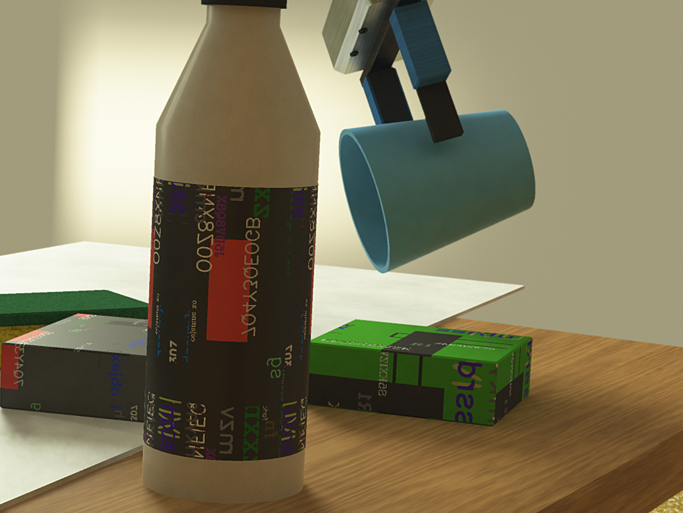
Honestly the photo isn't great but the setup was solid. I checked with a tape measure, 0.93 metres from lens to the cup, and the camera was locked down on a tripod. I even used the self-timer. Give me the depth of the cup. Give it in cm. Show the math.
Distance ≈ 93.0 cm (from the question)
Answer: 93.0 cm
